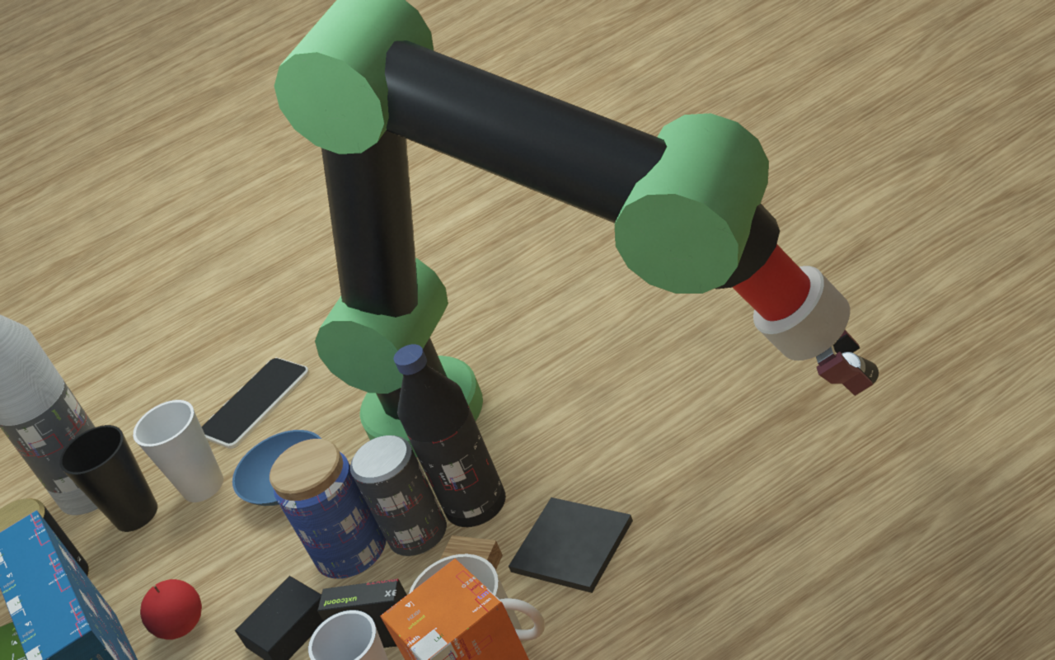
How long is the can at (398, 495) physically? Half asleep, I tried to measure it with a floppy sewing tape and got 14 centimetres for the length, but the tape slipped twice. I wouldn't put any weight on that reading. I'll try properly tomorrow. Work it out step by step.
Depth ≈ 136.5 cm
Edge pixels: (371, 441), (426, 551)
Apparent size = √((426 - 371)² + (551 - 441)²) = 123 px
Focal length ≈ 1320 px
Physical size = depth · apparent size / focal length = 136.5 · 123 / 1320 = 12.7 cm
